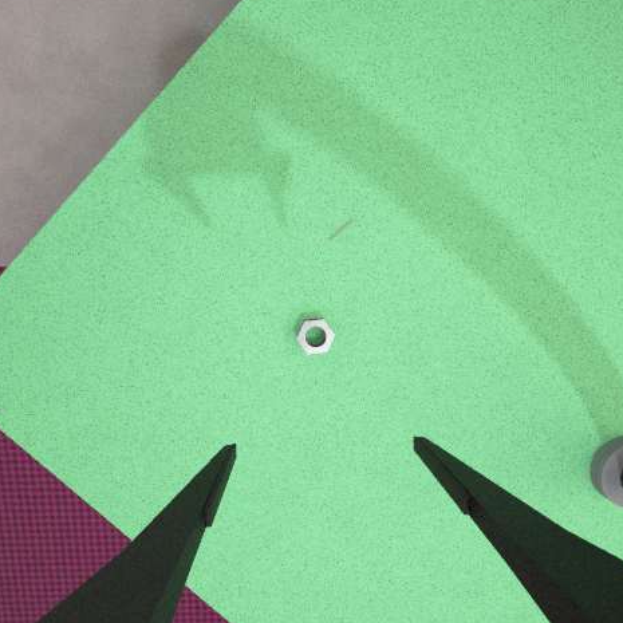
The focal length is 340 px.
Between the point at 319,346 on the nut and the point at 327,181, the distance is 18.8 cm.
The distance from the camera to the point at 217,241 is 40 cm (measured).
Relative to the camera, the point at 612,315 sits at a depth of 42.3 cm.
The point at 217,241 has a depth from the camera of 40 cm.
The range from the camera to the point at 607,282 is 42 cm.
